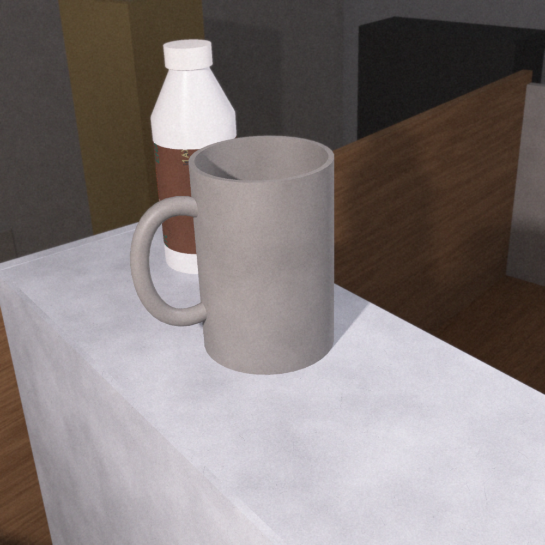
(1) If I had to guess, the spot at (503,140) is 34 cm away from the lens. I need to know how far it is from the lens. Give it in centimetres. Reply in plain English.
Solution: The camera is separated from the spot at (503,140) by 156.6 cm.
